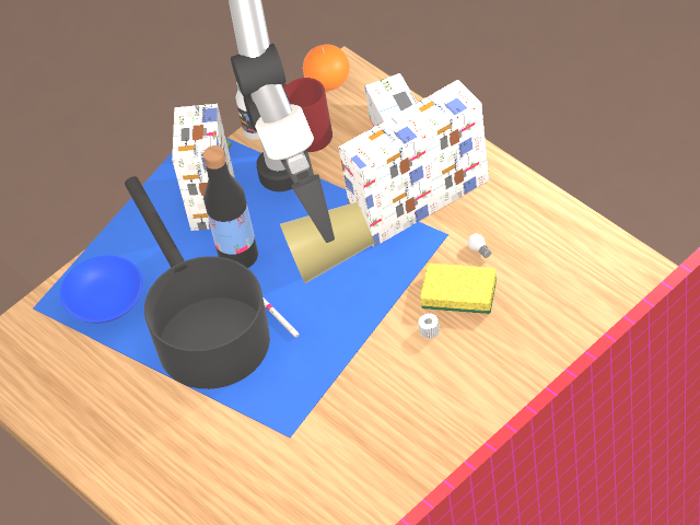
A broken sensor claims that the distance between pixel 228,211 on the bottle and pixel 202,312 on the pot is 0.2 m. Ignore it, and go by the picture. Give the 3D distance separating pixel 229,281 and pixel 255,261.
0.09 m
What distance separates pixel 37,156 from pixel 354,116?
1.2 m
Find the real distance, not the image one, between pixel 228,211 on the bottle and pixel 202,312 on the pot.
0.16 m
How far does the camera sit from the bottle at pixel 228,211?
3.14 m
